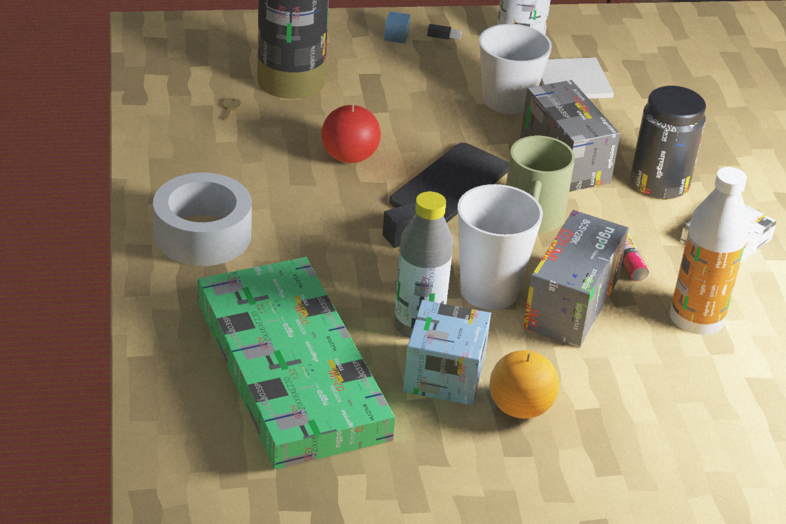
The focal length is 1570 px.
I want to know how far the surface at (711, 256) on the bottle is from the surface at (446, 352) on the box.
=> 1ft
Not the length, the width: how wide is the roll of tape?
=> 0.3ft
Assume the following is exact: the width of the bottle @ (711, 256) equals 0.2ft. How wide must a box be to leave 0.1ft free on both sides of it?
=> 0.4ft
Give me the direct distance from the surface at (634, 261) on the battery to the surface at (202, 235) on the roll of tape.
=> 1.6ft
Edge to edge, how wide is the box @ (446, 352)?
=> 0.3ft
